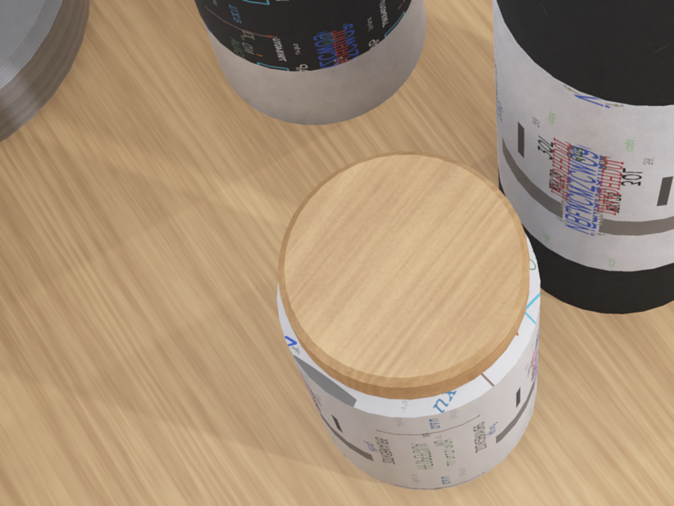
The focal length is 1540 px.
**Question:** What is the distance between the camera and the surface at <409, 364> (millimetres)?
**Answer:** ~382 millimetres

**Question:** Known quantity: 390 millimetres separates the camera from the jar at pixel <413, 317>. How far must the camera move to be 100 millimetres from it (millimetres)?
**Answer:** 290 millimetres

